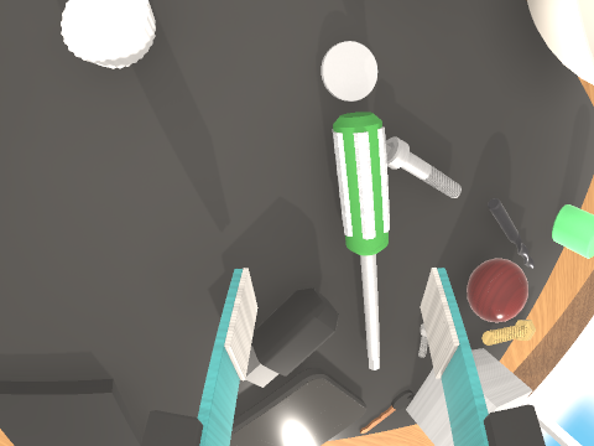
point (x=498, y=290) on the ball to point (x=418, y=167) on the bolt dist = 9 centimetres.
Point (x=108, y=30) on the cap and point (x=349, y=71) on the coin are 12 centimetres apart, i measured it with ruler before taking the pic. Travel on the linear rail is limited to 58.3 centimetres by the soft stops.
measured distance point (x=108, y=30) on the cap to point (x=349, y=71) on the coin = 12 centimetres.
